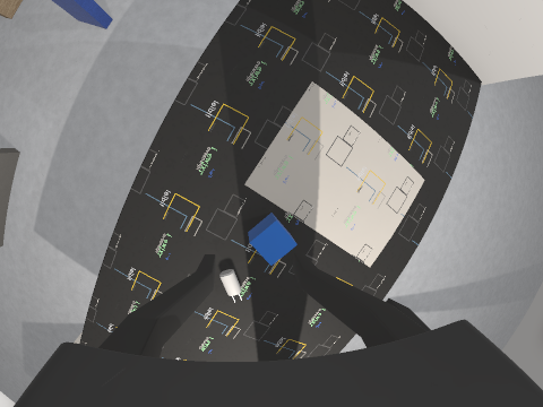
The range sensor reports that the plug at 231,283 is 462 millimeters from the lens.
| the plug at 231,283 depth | 462 millimeters |
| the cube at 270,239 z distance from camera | 419 millimeters |
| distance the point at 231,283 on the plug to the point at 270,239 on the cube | 127 millimeters |
